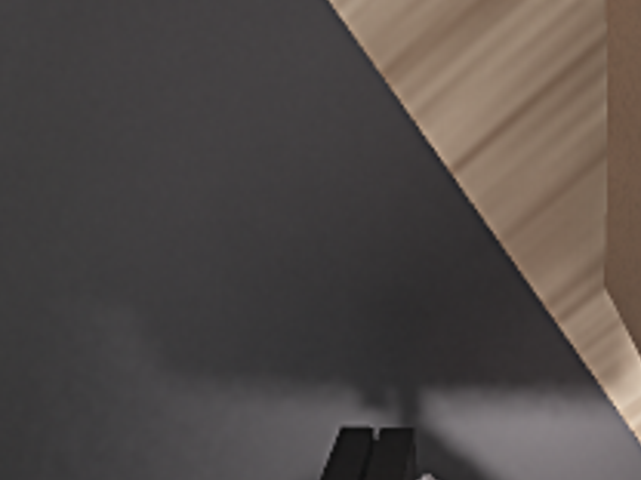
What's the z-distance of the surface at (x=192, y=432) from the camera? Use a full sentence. Seen from the camera, the surface at (x=192, y=432) lies at a depth of 5.4 in.
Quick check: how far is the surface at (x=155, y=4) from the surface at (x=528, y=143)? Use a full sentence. As the crow flies, the surface at (x=155, y=4) to the surface at (x=528, y=143) is 3.1 in.
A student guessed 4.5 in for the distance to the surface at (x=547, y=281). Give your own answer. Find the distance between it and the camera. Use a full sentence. The surface at (x=547, y=281) has a depth from the camera of 4.1 in.
